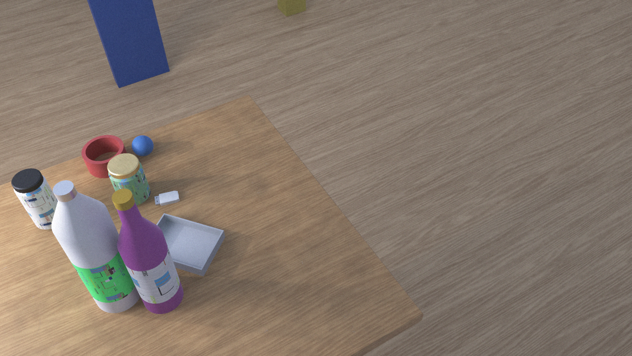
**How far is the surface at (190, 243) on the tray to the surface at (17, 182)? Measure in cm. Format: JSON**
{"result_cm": 35.3}

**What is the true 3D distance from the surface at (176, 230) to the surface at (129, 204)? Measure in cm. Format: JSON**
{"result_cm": 33.1}

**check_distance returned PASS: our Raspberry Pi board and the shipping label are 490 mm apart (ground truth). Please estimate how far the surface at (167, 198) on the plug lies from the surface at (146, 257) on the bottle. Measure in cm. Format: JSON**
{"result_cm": 32.4}

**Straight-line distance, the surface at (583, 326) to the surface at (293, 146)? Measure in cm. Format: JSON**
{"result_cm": 128.1}

